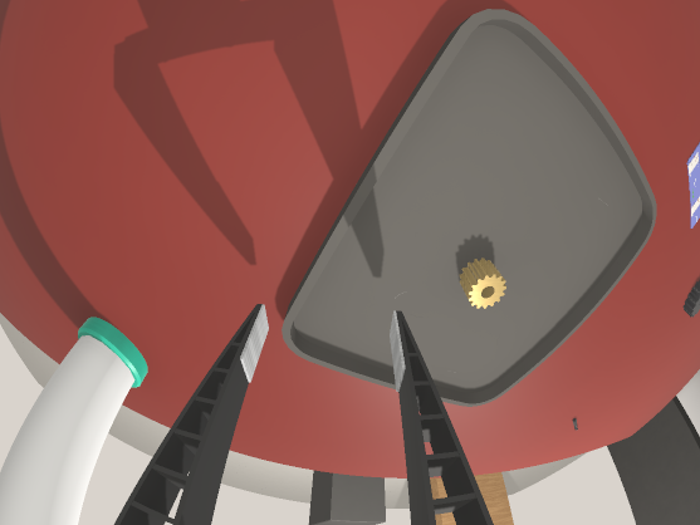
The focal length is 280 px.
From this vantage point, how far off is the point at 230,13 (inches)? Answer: roughly 3.5 in
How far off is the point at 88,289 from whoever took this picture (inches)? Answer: roughly 7 in
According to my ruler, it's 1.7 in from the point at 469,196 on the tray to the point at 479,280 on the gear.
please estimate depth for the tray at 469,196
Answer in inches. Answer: roughly 5.1 in
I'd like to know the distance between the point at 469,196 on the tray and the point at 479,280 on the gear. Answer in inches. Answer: 1.7 in
